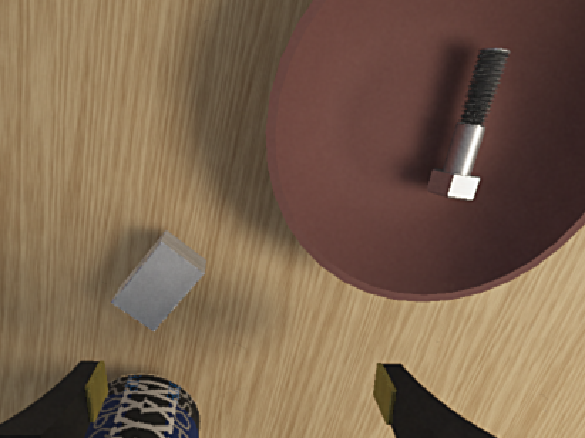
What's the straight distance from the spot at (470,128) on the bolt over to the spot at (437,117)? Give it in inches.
Roughly 0.6in.
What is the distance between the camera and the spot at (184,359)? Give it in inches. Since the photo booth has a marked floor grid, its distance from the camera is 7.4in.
The depth is 7.4in.
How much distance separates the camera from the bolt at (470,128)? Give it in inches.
The depth is 6.3in.
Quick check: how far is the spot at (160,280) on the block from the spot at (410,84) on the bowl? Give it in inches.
4.6in
